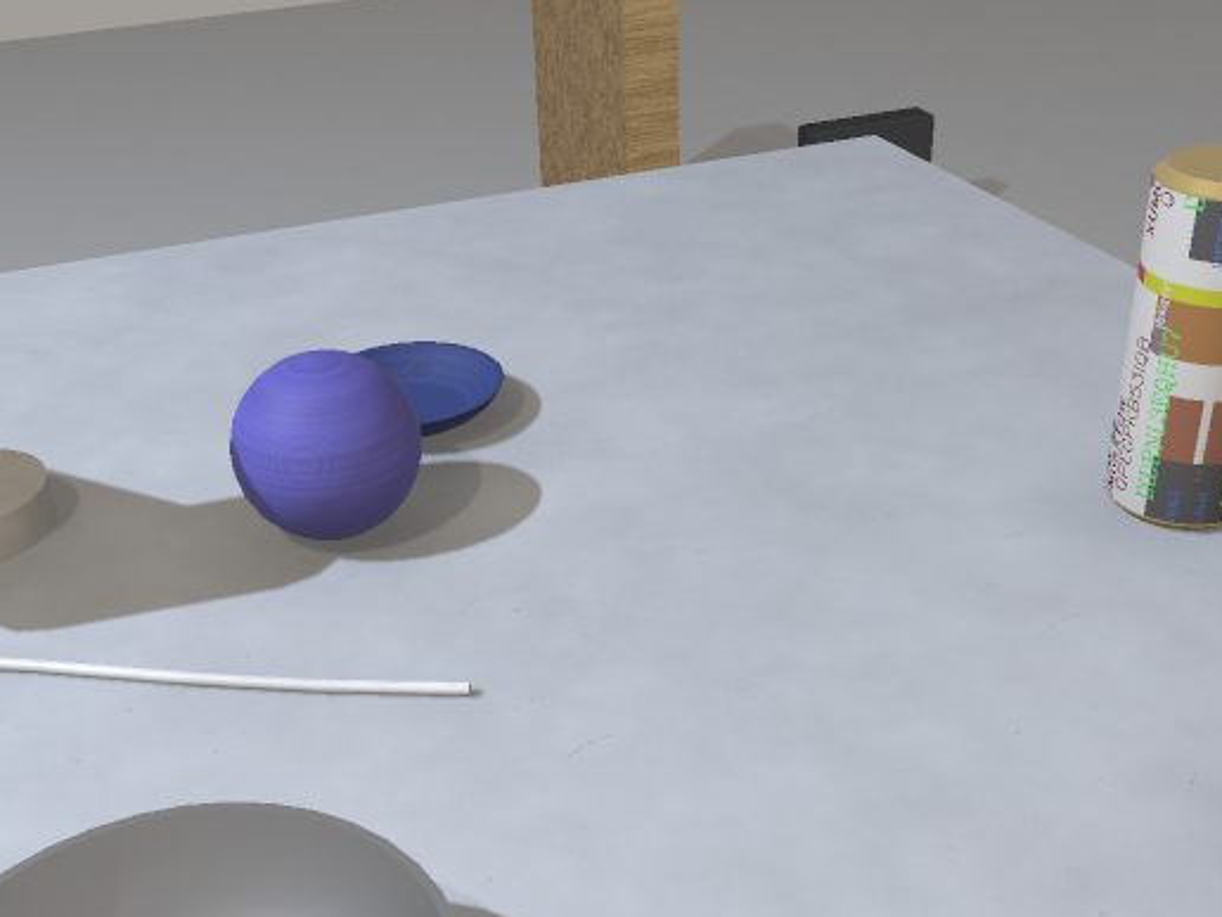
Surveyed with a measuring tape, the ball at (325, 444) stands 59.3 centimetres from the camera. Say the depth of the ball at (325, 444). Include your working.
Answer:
Depth = 59.3 cm (as stated)
No estimate is needed, so the answer is 59.3 cm.
